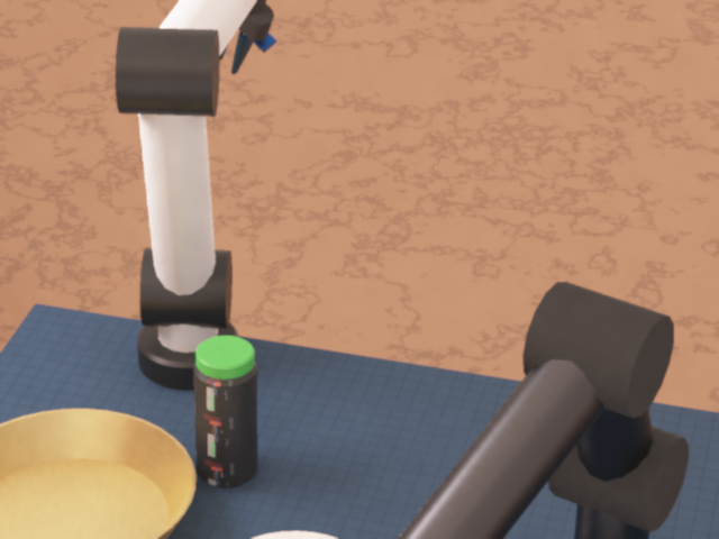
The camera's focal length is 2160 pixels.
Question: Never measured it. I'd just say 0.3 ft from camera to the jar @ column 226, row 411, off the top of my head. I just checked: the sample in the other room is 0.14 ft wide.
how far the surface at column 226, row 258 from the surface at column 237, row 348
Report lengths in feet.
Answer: Straight line: 0.6 ft.

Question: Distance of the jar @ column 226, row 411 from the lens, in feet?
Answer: Maybe 6.7 ft.

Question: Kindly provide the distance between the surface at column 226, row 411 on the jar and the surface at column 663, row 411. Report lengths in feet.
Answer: It comes to 1.6 ft.

